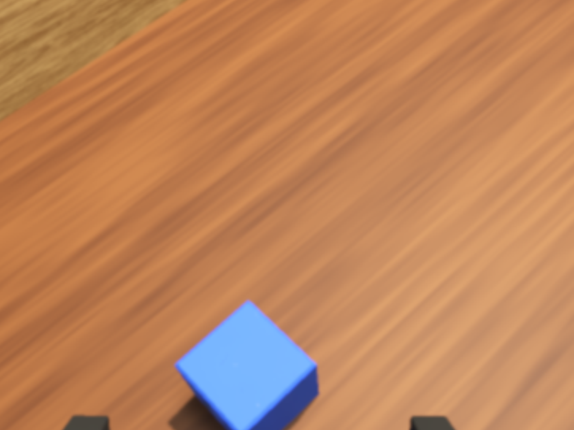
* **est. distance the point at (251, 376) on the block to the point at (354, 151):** 112 mm
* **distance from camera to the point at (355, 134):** 249 mm
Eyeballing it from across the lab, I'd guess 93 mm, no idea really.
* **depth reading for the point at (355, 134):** 249 mm
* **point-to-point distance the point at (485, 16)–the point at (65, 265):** 210 mm
